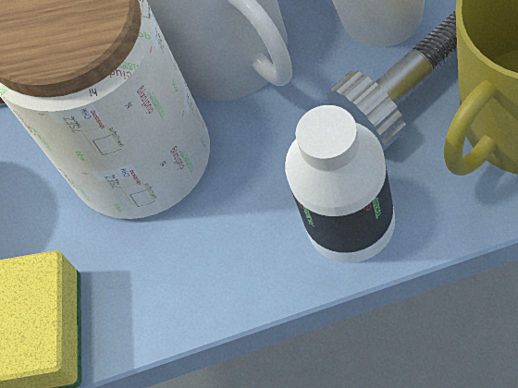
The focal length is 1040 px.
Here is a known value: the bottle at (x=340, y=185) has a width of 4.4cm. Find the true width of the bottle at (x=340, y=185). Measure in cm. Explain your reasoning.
Physical span ≈ 4.4 cm, as given
Answer: 4.4 cm
